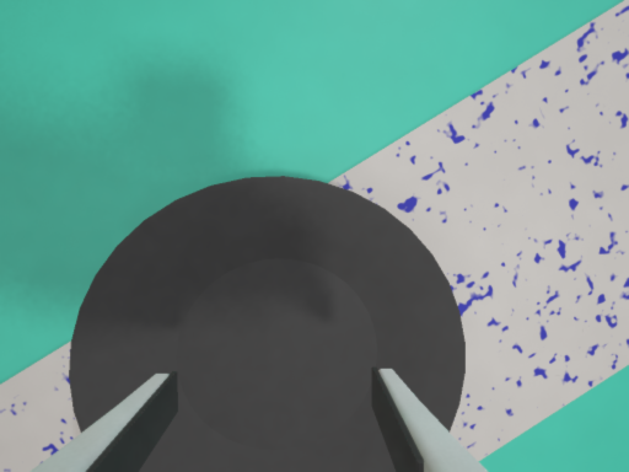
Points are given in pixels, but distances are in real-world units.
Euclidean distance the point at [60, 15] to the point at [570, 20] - 276 millimeters.
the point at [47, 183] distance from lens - 150 millimeters.
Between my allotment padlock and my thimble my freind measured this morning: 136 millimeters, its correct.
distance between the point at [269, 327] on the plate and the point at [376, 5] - 186 millimeters.
